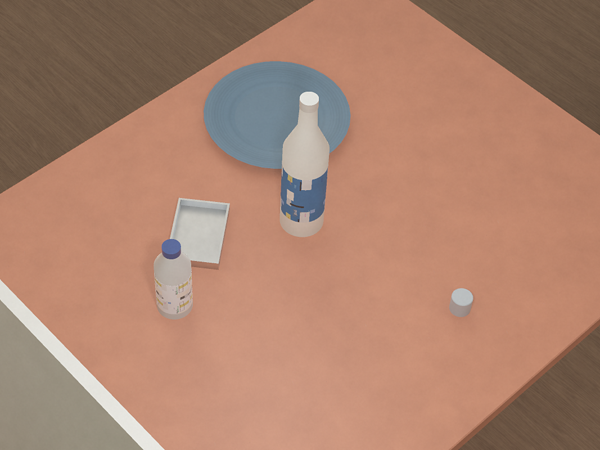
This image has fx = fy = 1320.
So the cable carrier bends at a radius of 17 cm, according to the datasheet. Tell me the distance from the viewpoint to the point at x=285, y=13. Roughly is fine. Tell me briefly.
Somewhere near 384 cm.
